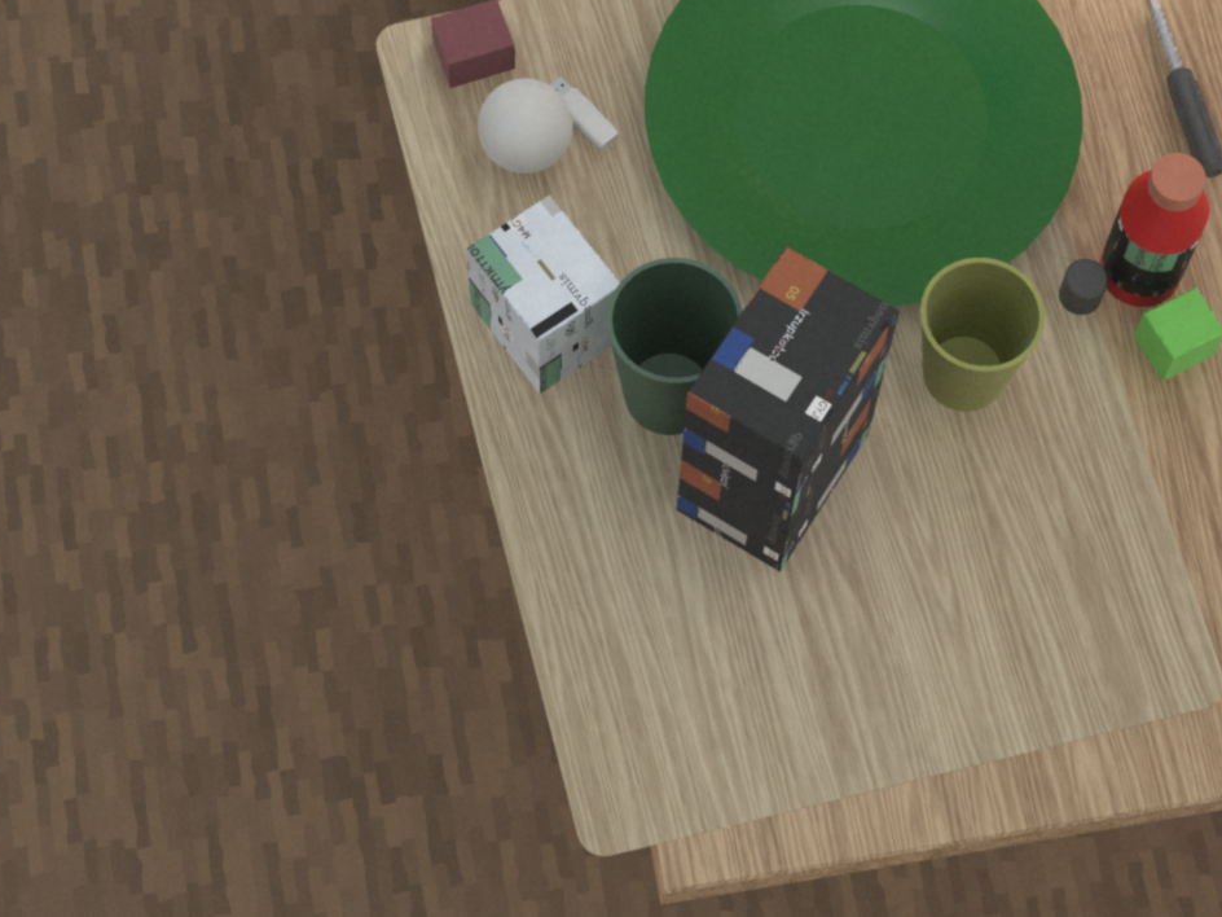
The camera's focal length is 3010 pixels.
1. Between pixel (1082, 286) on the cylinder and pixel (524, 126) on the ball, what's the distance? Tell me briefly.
The distance from pixel (1082, 286) on the cylinder to pixel (524, 126) on the ball is 0.34 meters.
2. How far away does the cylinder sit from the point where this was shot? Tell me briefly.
Along the camera's viewing axis, the cylinder is 1.75 meters out.
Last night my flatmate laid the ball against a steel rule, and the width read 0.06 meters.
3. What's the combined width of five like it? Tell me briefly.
That comes to 0.3 meters.
